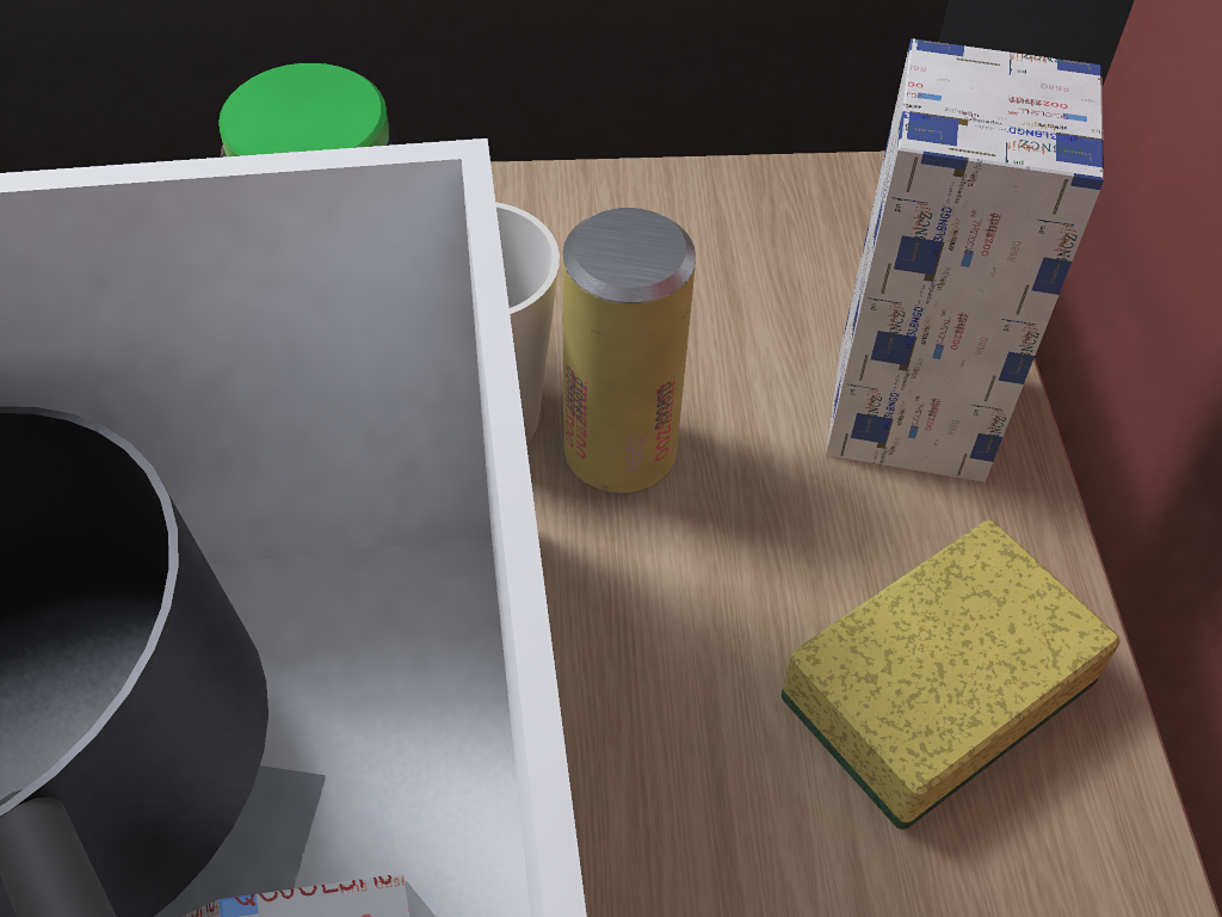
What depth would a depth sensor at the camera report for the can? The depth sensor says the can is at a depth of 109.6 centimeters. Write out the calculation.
Distance from the camera ~ 109.6 cm (given)
There's nothing to calculate: the depth is 109.6 cm.
